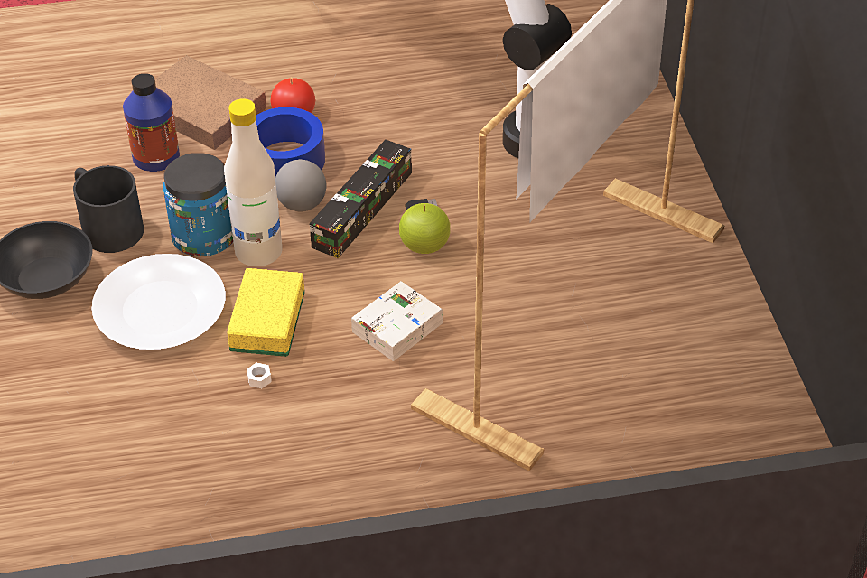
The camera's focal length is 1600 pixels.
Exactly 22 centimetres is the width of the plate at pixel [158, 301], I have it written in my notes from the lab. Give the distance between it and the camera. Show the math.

Actual span ≈ 22.0 cm (from the question)
Edge pixels: (92, 301), (224, 301)
Span in pixels = 224 − 92 = 132 px
Depth = focal length × actual span ÷ span in pixels = 1600 × 22.0 ÷ 132 = 266.7 cm
